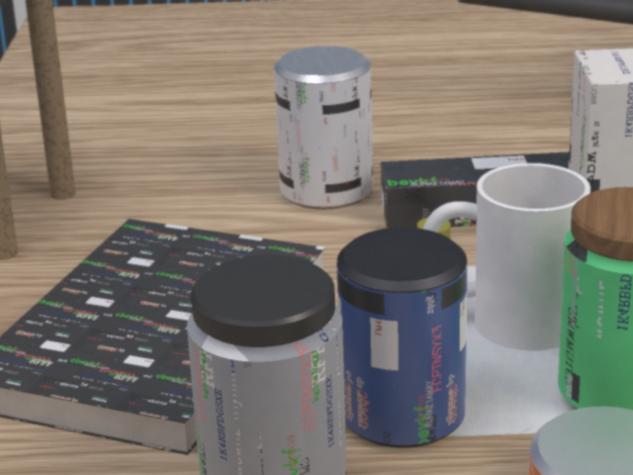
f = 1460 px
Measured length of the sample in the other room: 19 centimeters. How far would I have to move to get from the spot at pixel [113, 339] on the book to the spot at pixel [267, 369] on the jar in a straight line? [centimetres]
approximately 22.6 centimeters
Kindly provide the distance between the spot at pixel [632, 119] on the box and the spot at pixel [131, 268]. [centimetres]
approximately 35.7 centimeters
